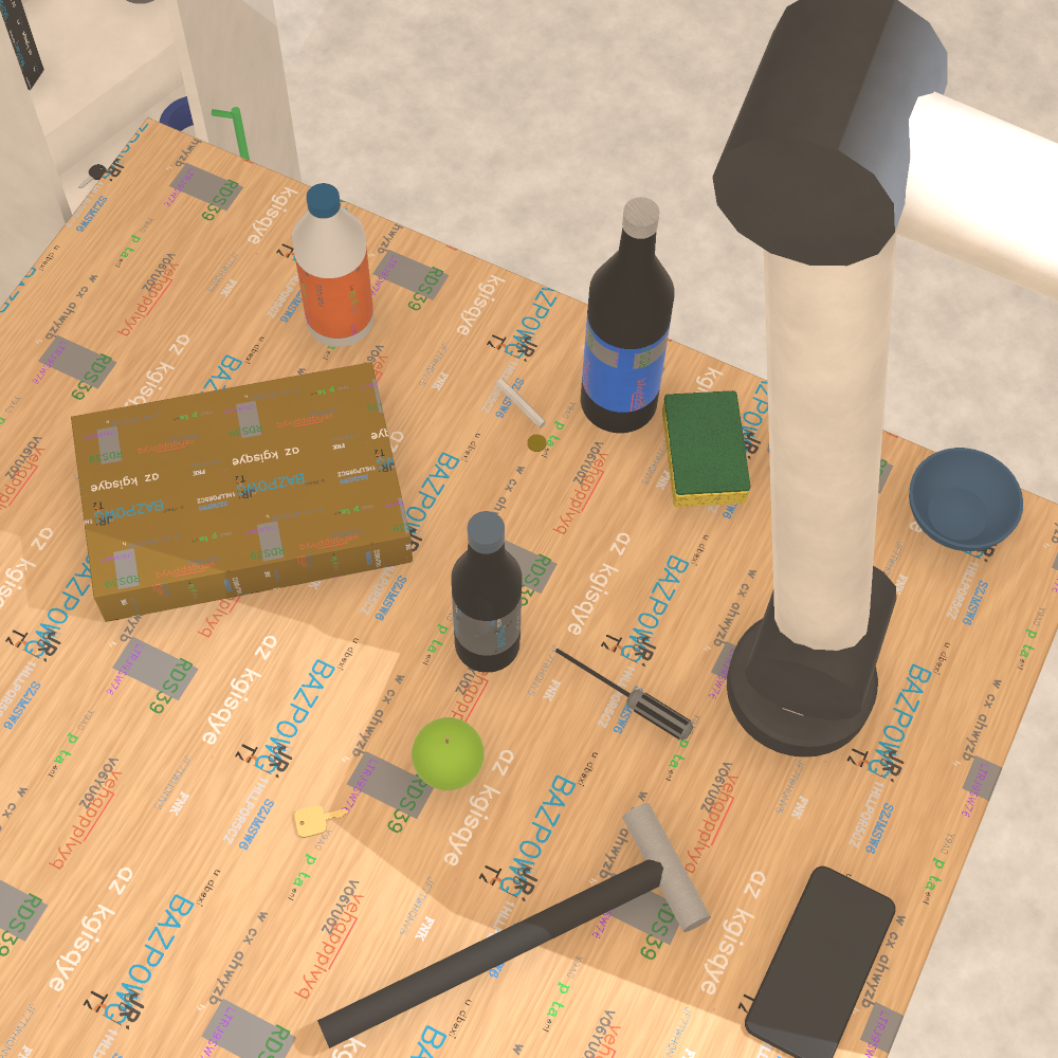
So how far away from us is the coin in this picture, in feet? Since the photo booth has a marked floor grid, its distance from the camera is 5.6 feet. The depth of the coin is 5.6 feet.
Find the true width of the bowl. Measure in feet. The true width of the bowl is 0.3 feet.
